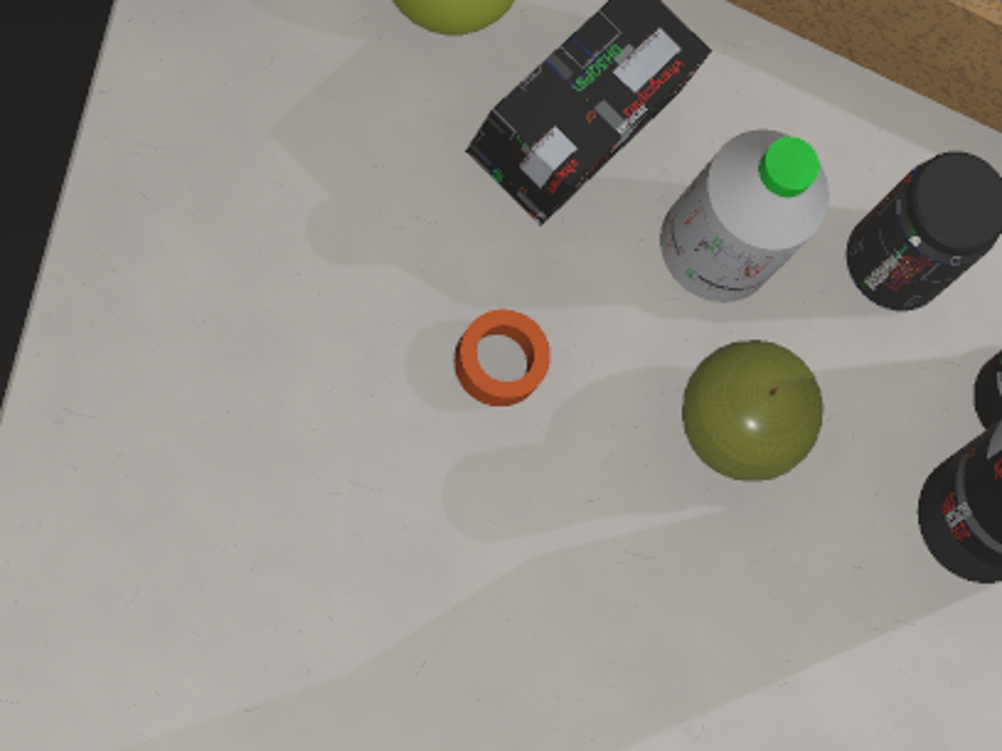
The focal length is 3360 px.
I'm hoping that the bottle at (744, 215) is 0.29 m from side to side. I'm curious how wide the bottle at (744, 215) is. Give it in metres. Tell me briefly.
Looks like 0.07 m.
